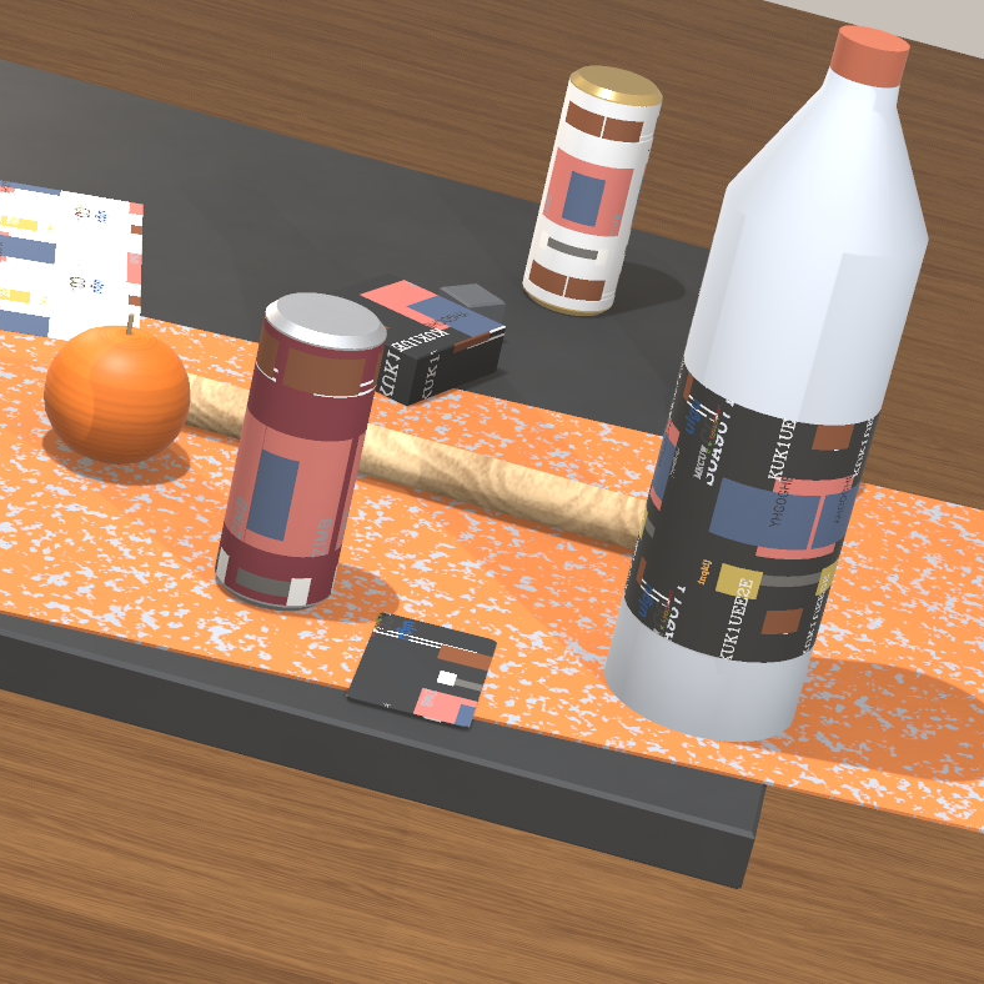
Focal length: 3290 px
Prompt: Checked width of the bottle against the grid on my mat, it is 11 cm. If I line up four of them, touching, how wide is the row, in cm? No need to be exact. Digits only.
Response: 44

